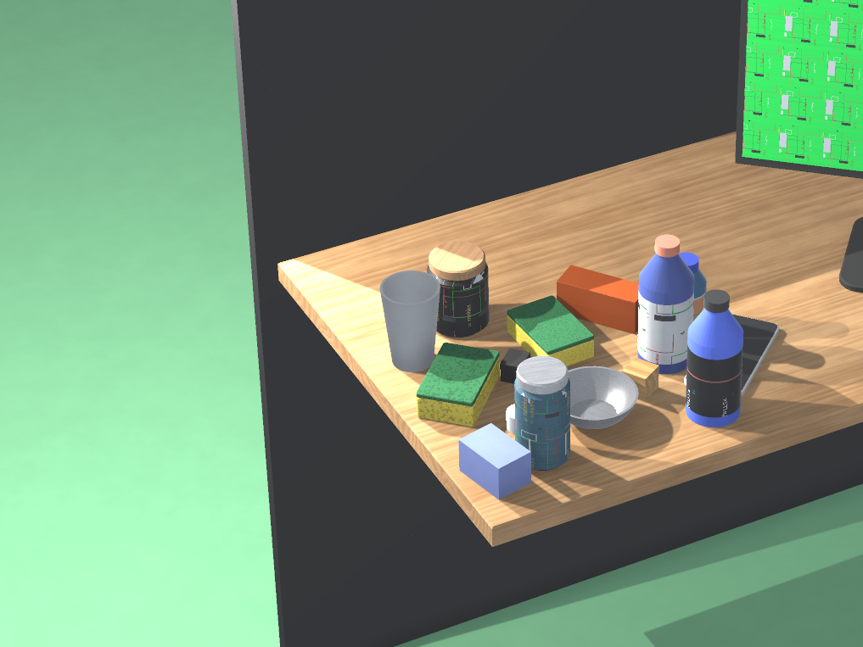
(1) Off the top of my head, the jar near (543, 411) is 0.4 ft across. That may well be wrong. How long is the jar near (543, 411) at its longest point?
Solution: About 0.4 ft, I think.
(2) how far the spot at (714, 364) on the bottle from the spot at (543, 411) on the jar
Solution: They're about 0.7 ft apart.
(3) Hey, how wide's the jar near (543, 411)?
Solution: Around 0.2 ft, I'd say.
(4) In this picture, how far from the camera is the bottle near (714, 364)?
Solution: Close to 11.4 ft.
